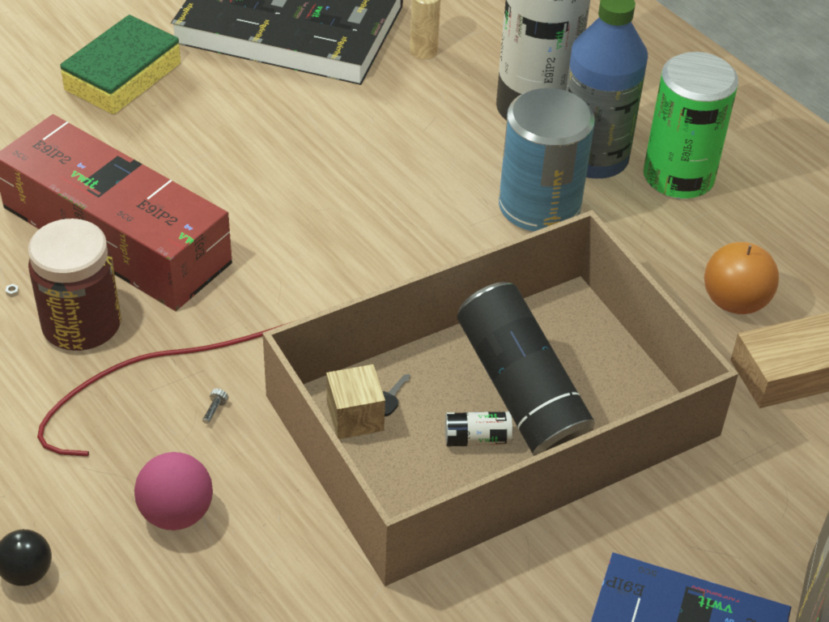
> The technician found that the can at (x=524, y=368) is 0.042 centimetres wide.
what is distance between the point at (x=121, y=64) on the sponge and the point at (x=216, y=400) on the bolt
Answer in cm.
It's about 40.8 centimetres.
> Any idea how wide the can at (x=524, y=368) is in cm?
0.042 centimetres can't be right. It looks like about 5.2 centimetres.
